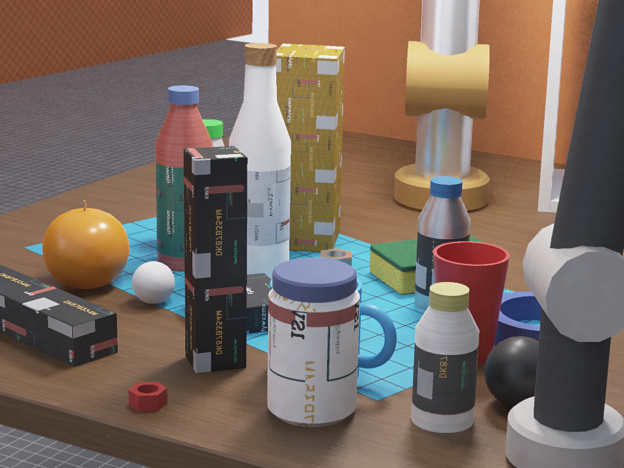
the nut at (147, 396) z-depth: 102.8 cm
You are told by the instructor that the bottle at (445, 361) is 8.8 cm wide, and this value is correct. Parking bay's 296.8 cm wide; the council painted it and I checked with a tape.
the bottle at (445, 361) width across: 8.8 cm
